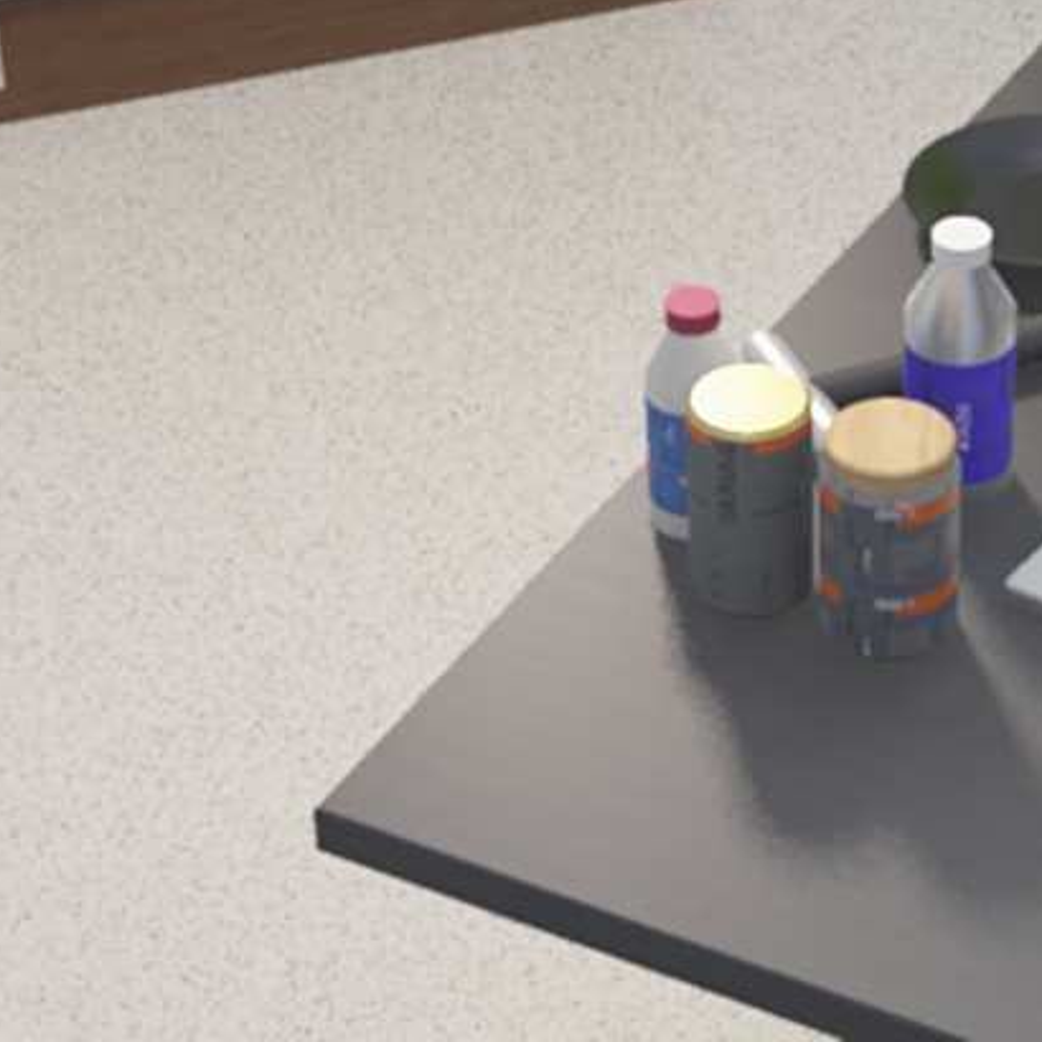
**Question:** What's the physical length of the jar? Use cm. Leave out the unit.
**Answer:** 13

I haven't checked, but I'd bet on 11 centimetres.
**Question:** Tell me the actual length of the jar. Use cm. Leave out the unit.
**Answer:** 13

